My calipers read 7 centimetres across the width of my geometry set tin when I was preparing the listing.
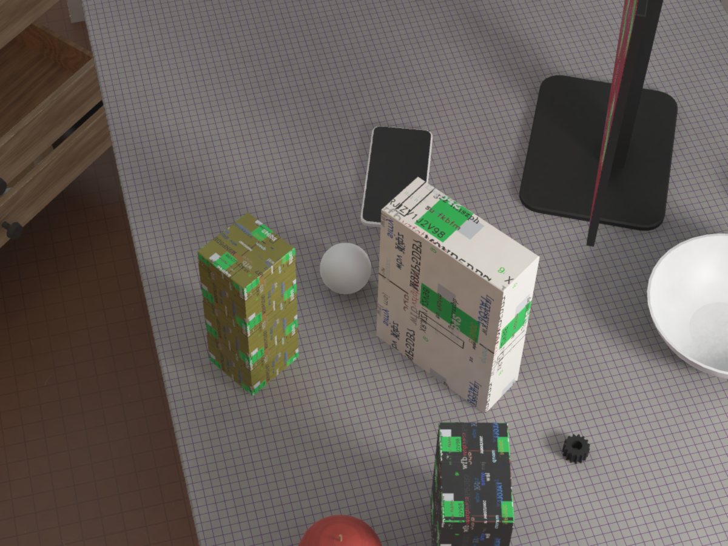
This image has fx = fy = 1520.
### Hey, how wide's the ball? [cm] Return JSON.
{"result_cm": 6}

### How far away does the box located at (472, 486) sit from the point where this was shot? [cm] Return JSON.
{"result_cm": 138}

